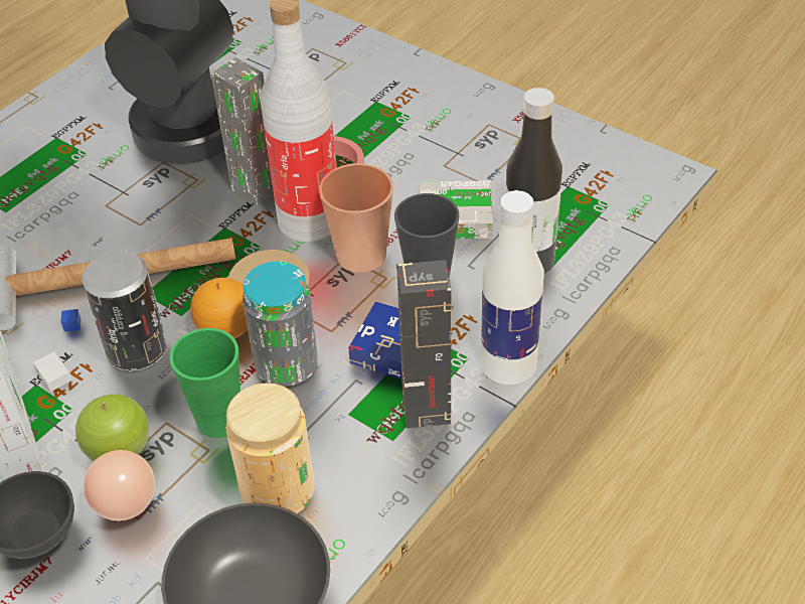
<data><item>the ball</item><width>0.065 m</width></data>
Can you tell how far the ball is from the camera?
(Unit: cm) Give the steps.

Actual span ≈ 6.5 cm (as stated)
Edge pixels: (84, 485), (154, 485)
Span in pixels = 154 - 84 = 70 px
Focal length ≈ 1210 px
Distance from the camera = focal length * actual span / span in pixels = 1210 * 6.5 / 70 = 112.4 cm
